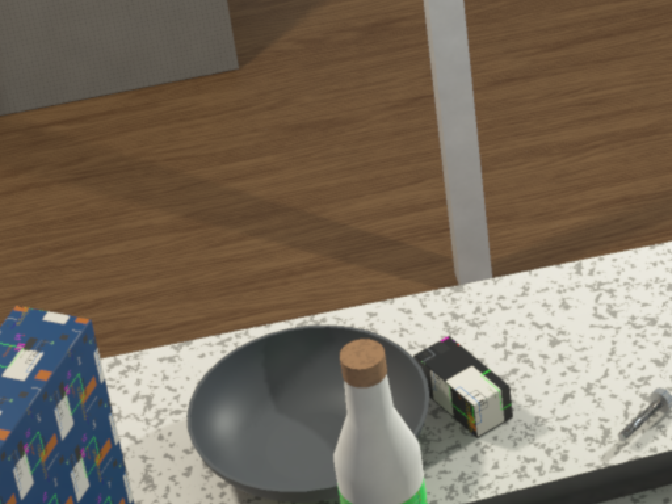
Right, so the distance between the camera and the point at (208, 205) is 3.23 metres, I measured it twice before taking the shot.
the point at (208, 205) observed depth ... 3.23 metres
